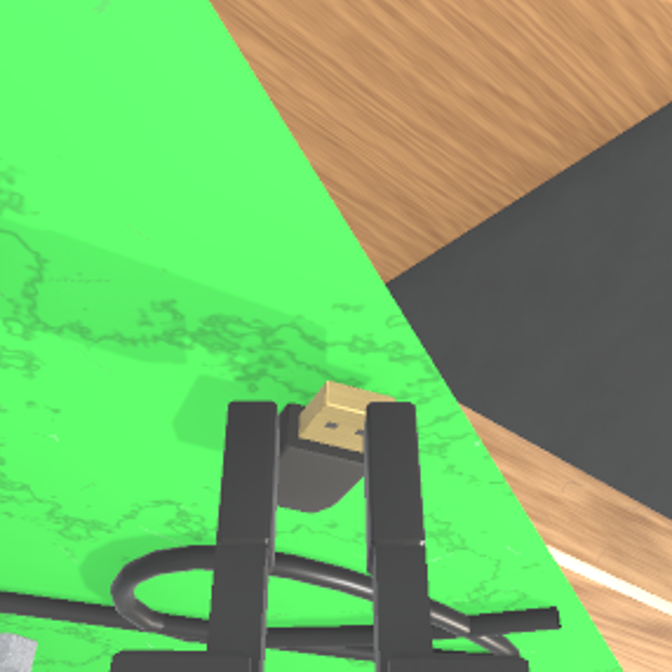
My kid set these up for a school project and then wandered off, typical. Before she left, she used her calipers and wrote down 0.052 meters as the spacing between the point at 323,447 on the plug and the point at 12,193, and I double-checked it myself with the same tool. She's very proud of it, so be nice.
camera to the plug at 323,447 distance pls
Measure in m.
Roughly 0.115 meters
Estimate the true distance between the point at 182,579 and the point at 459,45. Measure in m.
Roughly 0.571 meters
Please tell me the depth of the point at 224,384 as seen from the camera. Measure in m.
Roughly 0.114 meters
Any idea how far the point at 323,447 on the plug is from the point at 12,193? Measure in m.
0.052 meters
